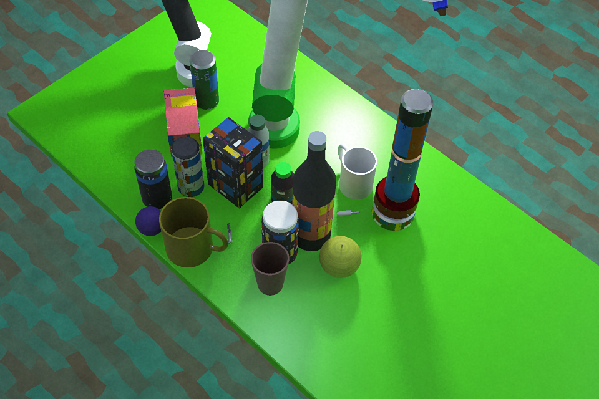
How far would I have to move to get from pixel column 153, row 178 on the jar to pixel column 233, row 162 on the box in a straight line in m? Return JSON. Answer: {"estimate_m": 0.16}
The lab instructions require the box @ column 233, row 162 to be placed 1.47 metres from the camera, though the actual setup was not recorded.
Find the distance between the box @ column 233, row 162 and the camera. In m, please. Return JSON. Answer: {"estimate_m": 1.51}
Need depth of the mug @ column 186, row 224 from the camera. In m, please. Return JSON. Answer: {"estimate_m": 1.59}
